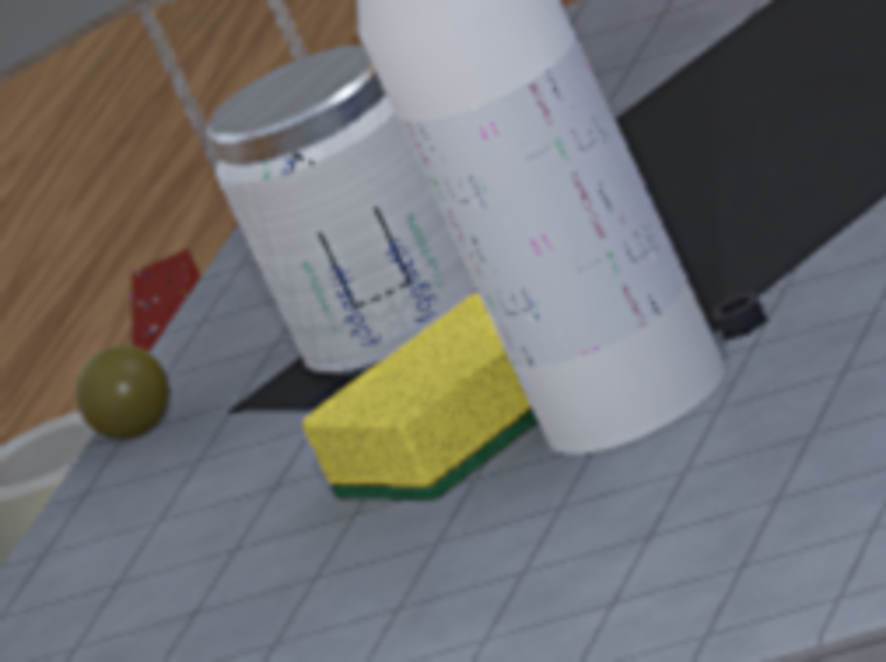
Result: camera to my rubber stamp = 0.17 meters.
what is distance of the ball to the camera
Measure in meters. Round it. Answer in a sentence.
Its depth is about 3.6 meters.
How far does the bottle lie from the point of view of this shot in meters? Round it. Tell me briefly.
About 3.3 meters.
